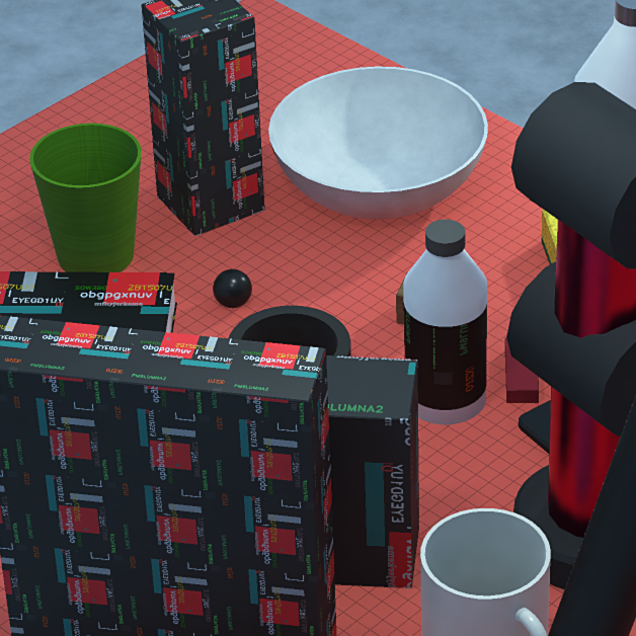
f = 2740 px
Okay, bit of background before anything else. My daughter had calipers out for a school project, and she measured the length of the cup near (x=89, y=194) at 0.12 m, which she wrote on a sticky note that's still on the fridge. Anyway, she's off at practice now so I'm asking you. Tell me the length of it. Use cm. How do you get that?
Physical size = 12.0 cm, as given
So the length is 12.0 cm.
